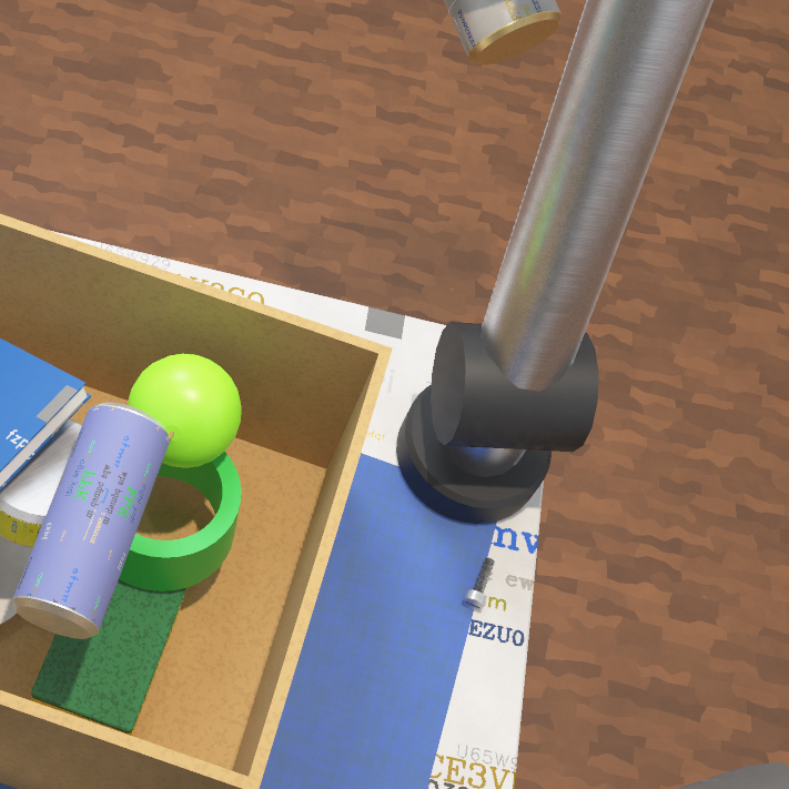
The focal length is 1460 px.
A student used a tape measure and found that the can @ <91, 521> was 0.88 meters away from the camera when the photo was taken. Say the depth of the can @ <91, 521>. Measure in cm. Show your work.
Distance from the camera = 88.0 cm (from the question)
So the depth is 88.0 cm.
